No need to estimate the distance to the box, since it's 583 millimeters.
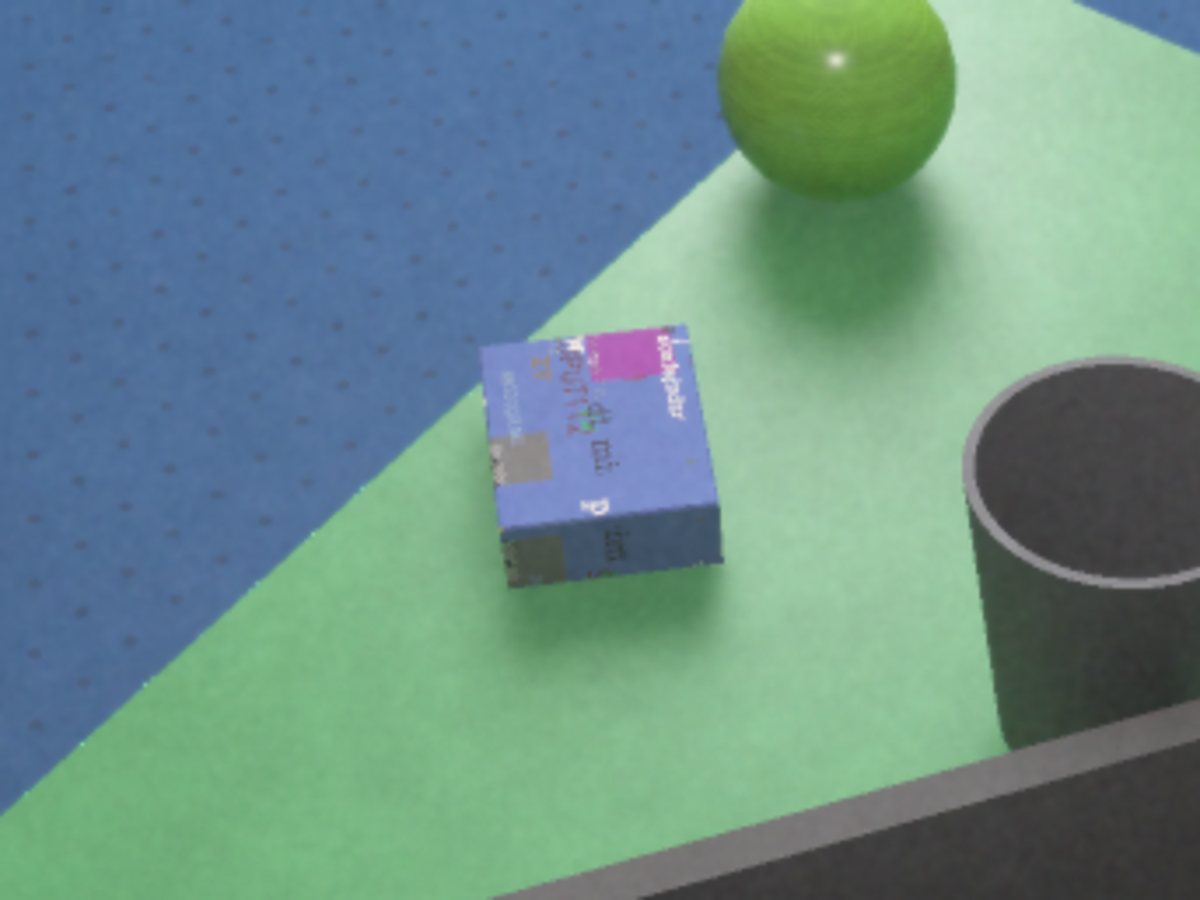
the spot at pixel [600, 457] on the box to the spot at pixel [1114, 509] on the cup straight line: 109 millimeters
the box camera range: 583 millimeters
